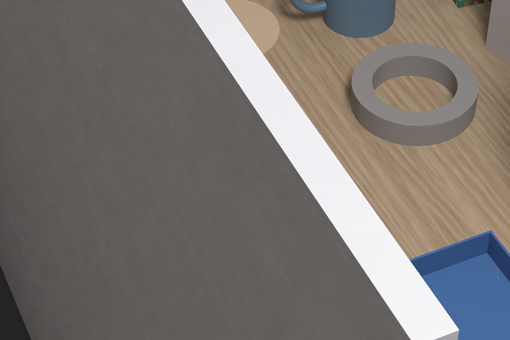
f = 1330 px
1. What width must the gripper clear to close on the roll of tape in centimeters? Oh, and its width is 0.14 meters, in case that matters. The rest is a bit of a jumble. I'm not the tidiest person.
14 cm
